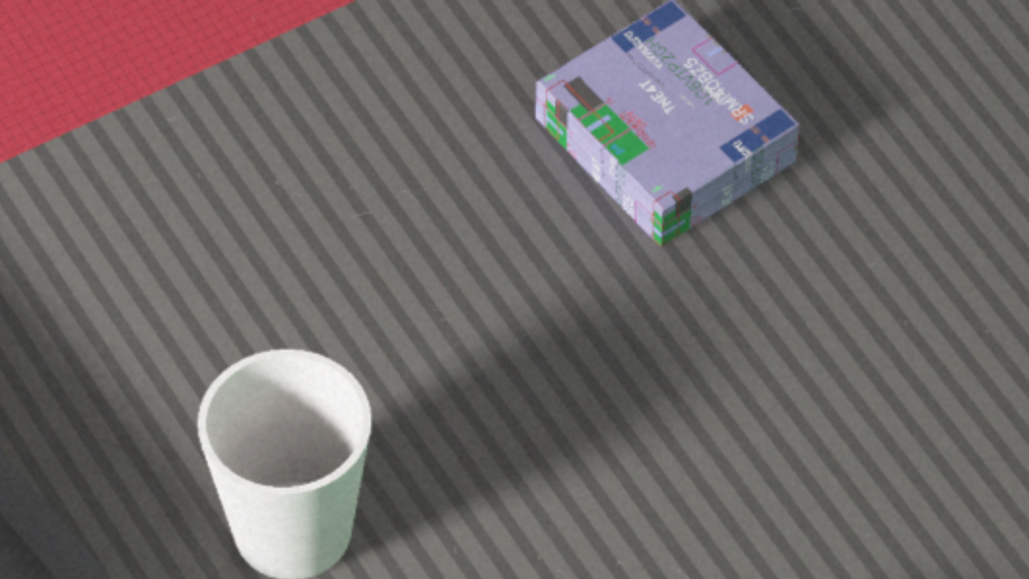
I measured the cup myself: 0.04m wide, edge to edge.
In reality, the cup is 0.04m wide.
